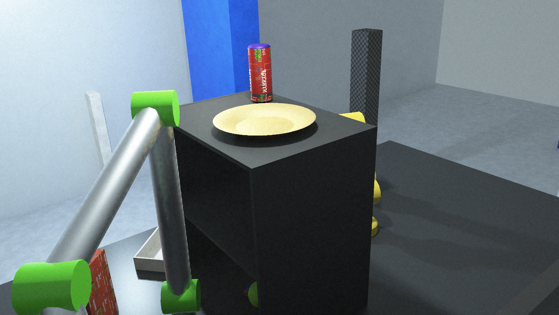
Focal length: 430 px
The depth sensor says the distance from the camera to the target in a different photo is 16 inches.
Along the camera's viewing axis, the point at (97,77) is 116.1 inches out.
